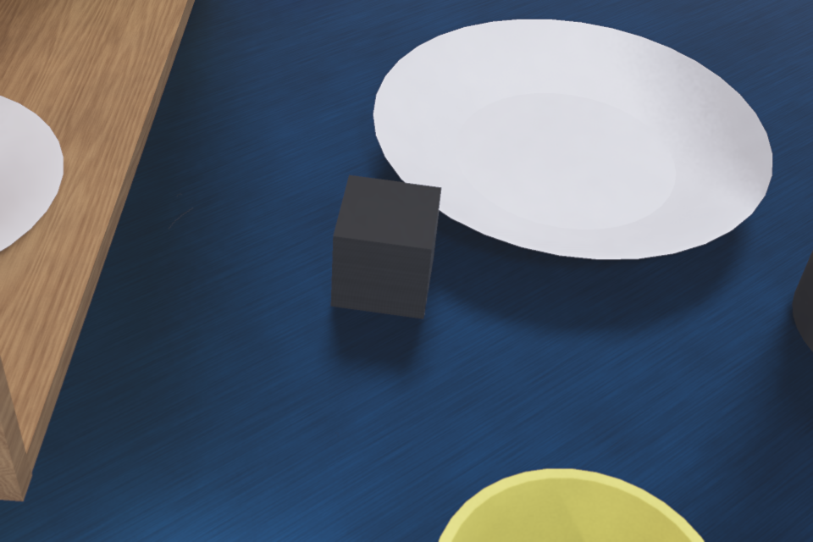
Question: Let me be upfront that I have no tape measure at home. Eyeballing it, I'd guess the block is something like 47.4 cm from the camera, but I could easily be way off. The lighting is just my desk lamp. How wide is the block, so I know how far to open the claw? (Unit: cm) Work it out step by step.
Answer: Distance ≈ 45.9 cm
Edge pixels: (333, 239), (434, 253)
Span in pixels = sqrt((434 - 333)^2 + (253 - 239)^2) = 102 px
Focal length ≈ 1130 px
Actual span = distance * span in pixels / focal length = 45.9 * 102 / 1130 = 4.1 cm
